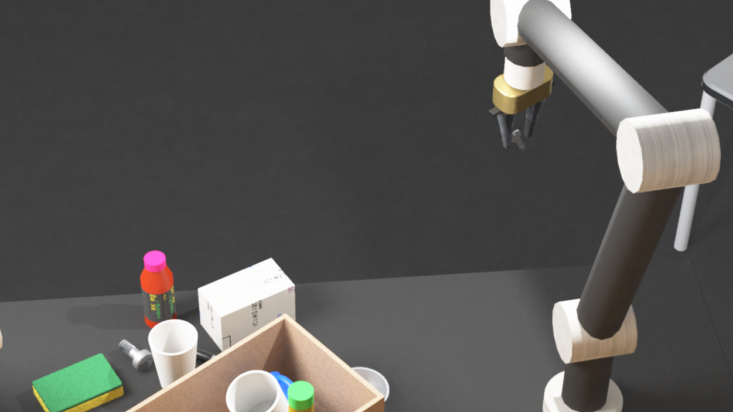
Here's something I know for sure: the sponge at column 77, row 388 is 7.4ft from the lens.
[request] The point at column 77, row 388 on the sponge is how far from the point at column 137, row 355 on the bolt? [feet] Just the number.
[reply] 0.3
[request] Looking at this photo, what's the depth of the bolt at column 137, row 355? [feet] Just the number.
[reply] 7.5
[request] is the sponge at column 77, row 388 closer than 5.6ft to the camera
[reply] no
